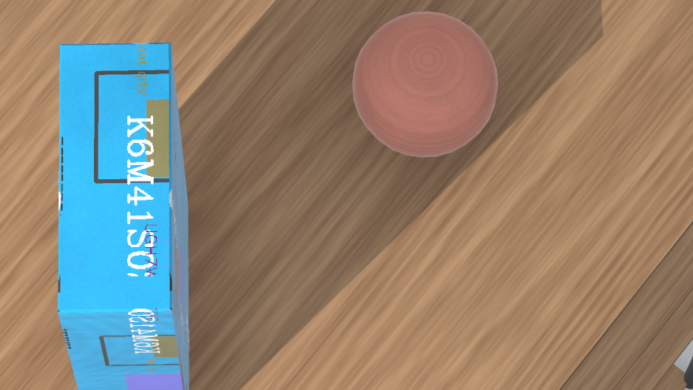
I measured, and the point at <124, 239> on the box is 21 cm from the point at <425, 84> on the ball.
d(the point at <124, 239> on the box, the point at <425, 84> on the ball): 21 cm
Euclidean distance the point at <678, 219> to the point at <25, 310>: 28.2 cm
